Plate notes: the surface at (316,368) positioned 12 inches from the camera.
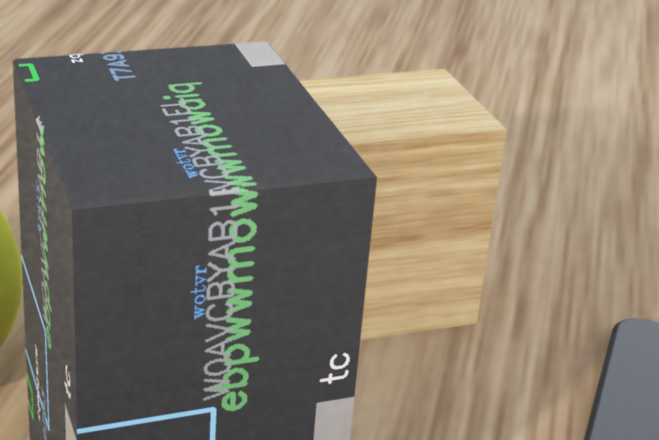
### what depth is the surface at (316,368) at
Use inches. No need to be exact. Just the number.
12

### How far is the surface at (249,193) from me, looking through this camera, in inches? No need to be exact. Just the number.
11

